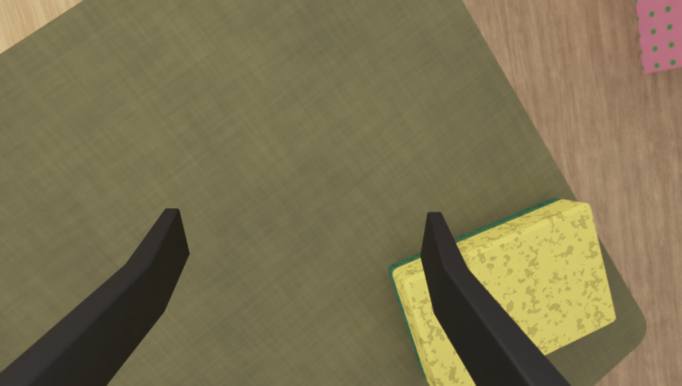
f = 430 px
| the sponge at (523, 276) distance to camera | 8.1 inches |
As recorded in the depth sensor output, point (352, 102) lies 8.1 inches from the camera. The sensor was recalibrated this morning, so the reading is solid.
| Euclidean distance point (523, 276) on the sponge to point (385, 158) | 3.5 inches |
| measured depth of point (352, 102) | 8.1 inches |
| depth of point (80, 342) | 3.2 inches |
